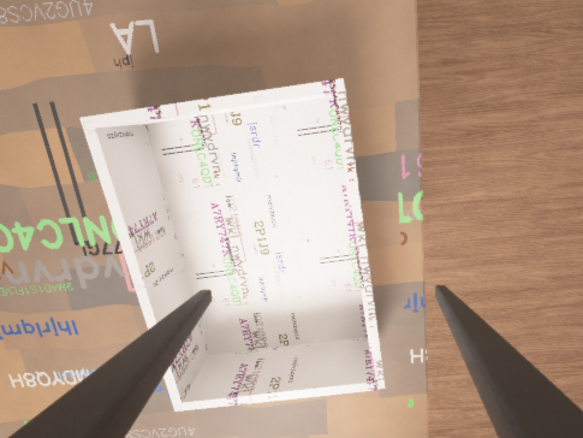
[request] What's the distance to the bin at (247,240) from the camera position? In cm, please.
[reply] about 29.2 centimeters
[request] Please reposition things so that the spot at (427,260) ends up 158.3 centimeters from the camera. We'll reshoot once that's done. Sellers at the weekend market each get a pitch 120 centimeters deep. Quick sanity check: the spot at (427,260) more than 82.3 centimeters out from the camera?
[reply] yes
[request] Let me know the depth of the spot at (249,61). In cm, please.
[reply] about 25.1 centimeters
